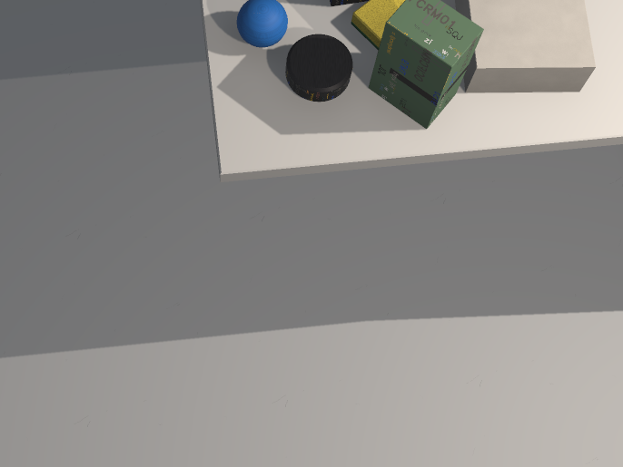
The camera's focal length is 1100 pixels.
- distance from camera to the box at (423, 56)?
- 1.27 m
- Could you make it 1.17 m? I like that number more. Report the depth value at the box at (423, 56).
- 1.27 m
